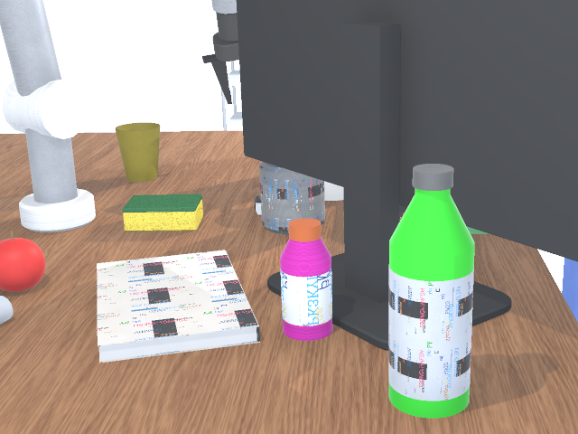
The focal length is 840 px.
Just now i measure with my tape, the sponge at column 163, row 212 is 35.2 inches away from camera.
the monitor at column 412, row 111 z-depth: 25.1 inches
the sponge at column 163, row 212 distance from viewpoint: 35.2 inches
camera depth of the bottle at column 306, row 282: 24.6 inches
